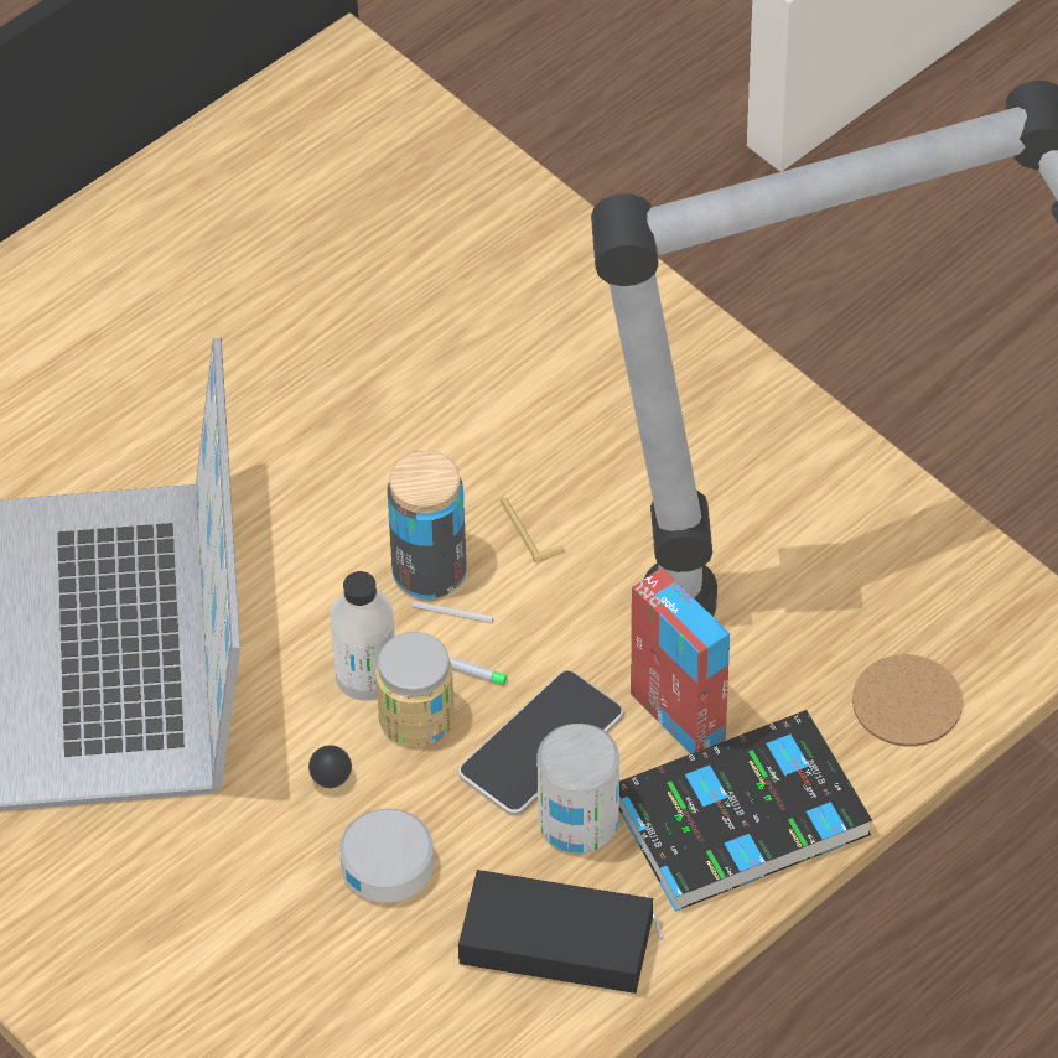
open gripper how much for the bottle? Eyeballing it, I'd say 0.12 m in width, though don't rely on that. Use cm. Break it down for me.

Distance: about 401.3 cm
Opposite edges: (332, 637), (393, 633)
Apparent size = sqrt((393 - 332)^2 + (637 - 633)^2) = 61 px
Focal length: about 4350 px
Actual size = distance * apparent size / focal length = 401.3 * 61 / 4350 = 5.6 cm
